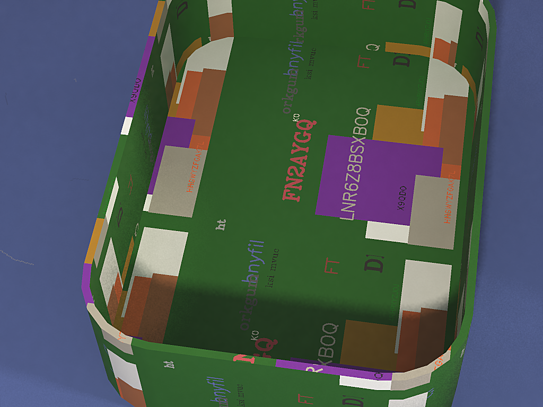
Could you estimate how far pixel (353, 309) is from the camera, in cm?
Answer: 48 centimeters
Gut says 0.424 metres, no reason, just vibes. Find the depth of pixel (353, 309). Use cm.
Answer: 48 centimeters
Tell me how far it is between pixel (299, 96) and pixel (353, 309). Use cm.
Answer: 10.6 centimeters
